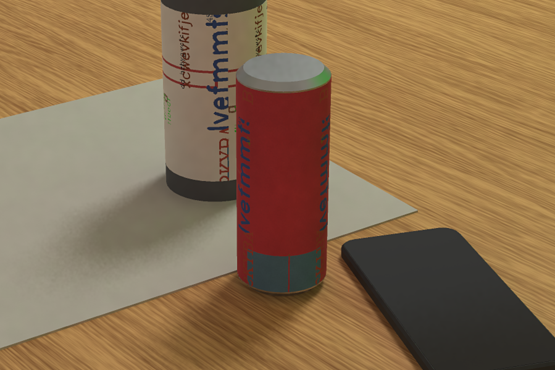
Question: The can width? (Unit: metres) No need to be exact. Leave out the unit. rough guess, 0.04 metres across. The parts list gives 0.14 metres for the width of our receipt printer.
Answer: 0.05

